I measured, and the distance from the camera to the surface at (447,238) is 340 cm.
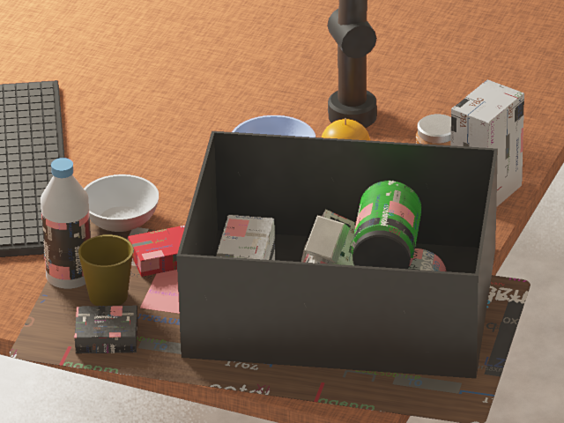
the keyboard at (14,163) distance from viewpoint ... 352 cm
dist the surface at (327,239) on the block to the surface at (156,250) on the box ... 20 cm
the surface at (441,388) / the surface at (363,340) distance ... 9 cm
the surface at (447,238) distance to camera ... 340 cm
